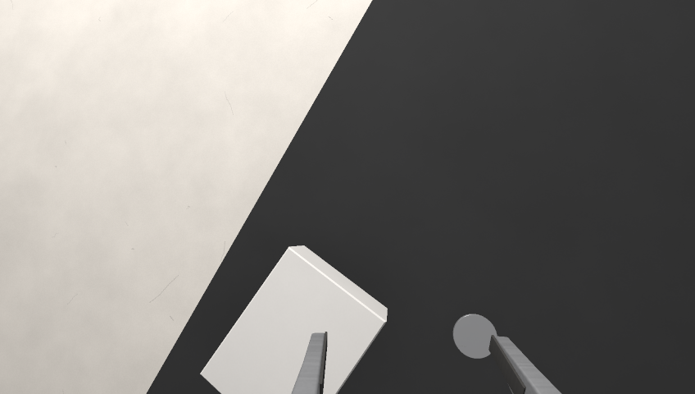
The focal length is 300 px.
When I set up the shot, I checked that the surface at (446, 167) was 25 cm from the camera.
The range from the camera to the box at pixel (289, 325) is 21 cm.
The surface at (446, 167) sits 25 cm from the camera.
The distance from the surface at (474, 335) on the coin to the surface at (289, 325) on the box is 14 cm.
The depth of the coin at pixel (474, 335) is 23 cm.
